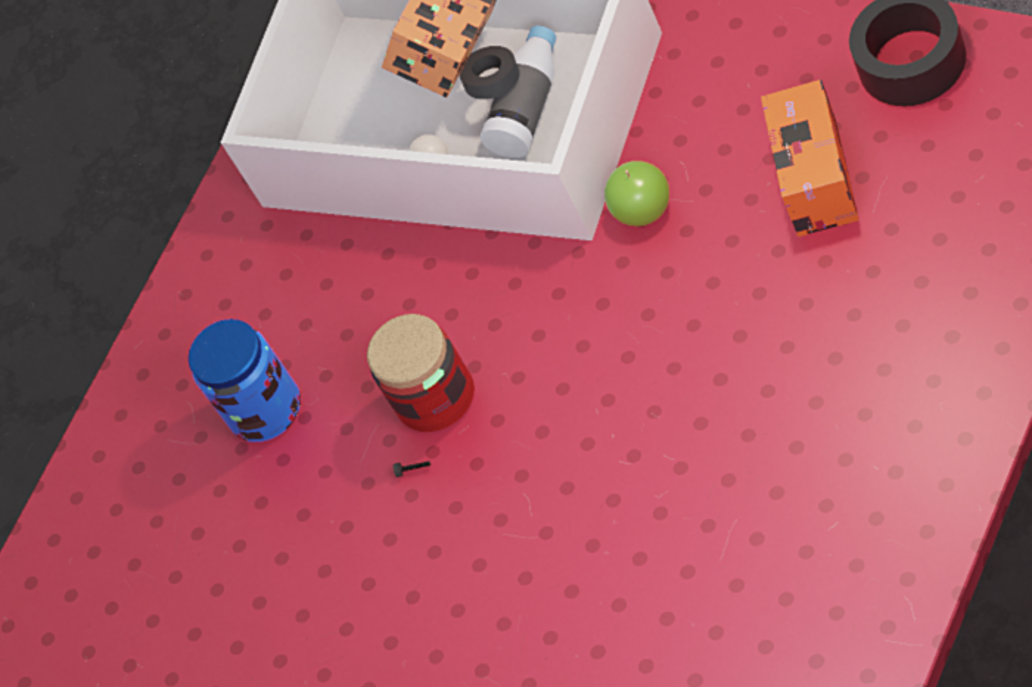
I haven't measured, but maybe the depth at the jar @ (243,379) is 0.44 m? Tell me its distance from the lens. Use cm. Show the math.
True span ≈ 13.5 cm
Endpoints: (205, 327), (283, 431)
Apparent span = sqrt((283 - 205)^2 + (431 - 327)^2) = 130 px
Focal length ≈ 3020 px
Depth = focal length * true span / apparent span = 3020 * 13.5 / 130 = 313.6 cm
